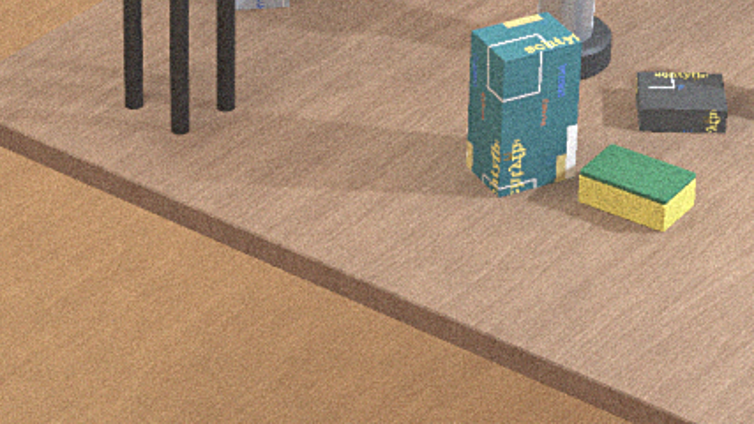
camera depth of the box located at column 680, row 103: 366 cm
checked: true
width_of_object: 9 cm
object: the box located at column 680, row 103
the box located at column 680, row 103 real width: 9 cm
